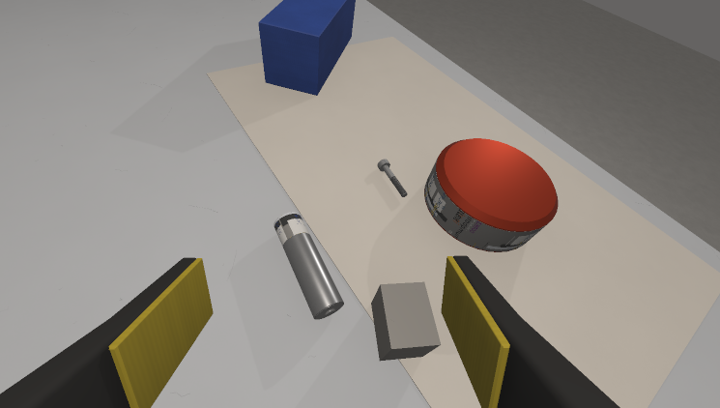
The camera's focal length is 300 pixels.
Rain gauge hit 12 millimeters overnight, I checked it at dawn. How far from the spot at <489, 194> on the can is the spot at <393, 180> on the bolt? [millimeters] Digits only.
69

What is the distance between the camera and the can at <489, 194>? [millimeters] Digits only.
196

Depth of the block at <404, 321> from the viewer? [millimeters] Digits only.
145

